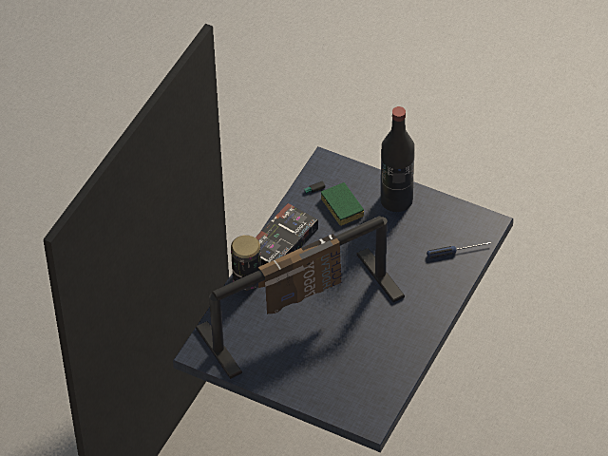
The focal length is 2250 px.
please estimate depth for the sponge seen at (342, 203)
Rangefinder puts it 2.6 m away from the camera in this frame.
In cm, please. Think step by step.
Depth ≈ 260.0 cm (as stated)
No estimate is needed, so the answer is 260.0 cm.
